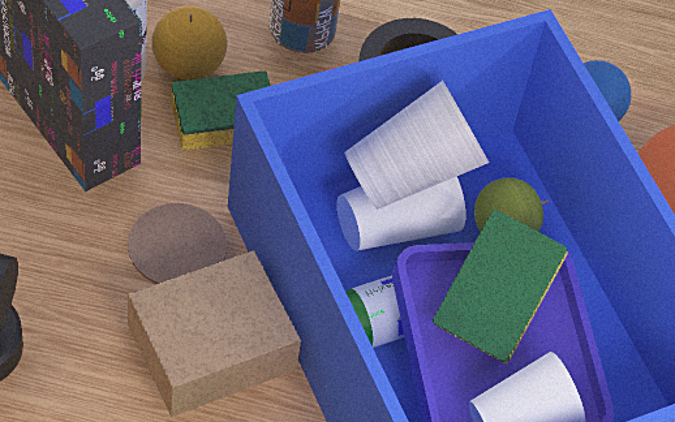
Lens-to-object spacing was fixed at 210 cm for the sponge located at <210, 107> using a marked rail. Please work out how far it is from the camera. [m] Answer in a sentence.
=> I'll go with the given 2.1 m.
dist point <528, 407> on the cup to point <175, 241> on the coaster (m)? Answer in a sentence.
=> It comes to 0.48 m.
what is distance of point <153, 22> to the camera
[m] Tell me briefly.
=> Depth: 2.21 m.
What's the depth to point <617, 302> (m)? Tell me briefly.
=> 2.03 m.
